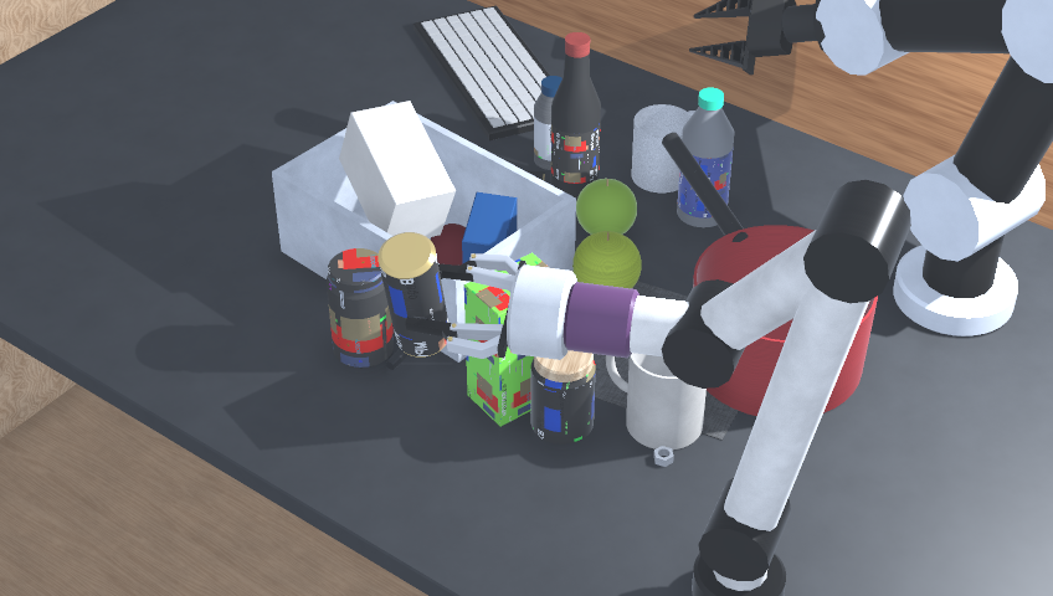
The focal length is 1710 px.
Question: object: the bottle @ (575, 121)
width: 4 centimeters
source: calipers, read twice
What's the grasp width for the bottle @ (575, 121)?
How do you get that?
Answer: Actual size ≈ 4.0 cm (your figure)
So the width is 4.0 cm.
